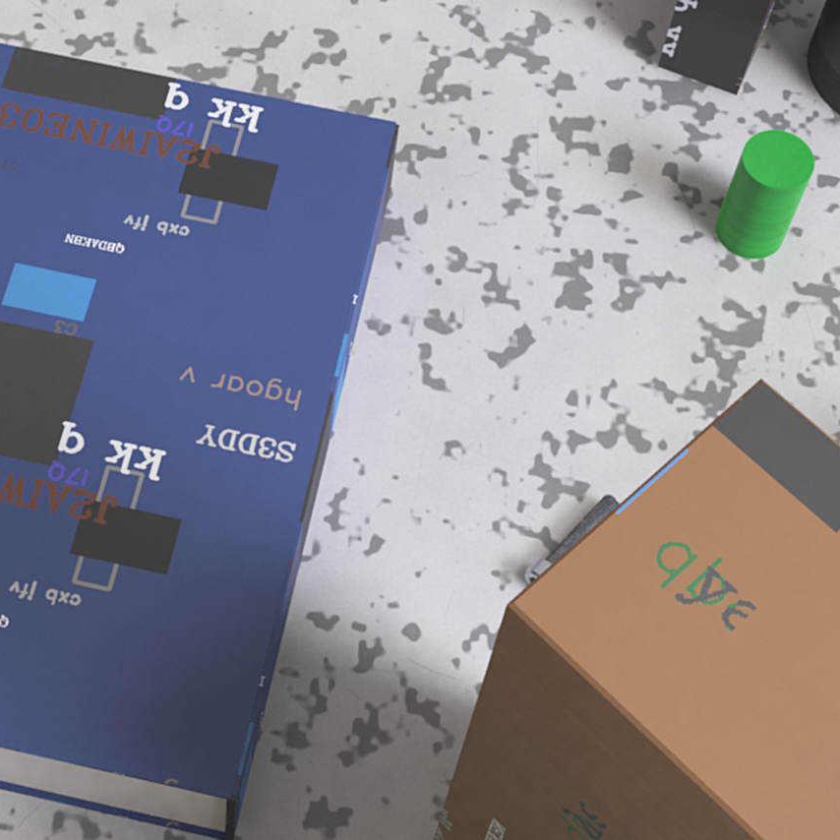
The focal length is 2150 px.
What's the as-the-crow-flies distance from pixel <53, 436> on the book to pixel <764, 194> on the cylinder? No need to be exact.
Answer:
21 centimetres
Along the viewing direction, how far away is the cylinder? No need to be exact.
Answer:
61 centimetres
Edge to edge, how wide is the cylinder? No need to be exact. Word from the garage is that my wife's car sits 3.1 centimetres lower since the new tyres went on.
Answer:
2 centimetres
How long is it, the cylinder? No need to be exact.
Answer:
4 centimetres
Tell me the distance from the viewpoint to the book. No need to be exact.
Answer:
57 centimetres
